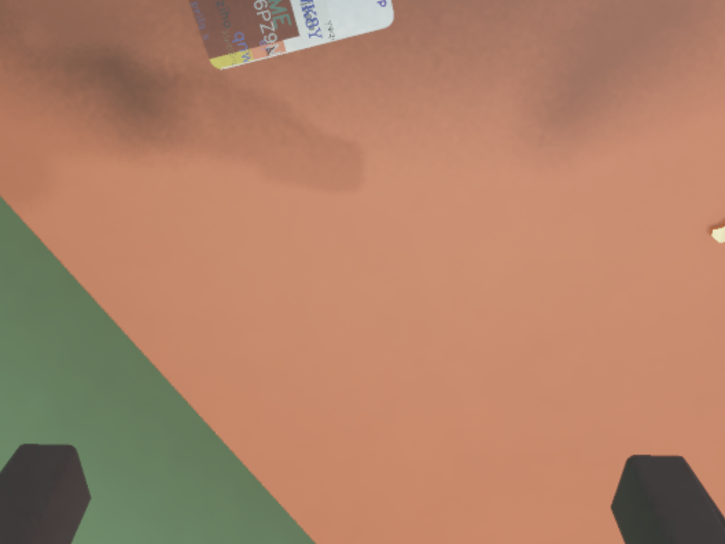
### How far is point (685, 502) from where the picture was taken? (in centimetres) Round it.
Roughly 10 centimetres from the viewpoint.

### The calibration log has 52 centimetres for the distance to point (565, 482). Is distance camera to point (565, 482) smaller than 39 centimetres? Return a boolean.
false

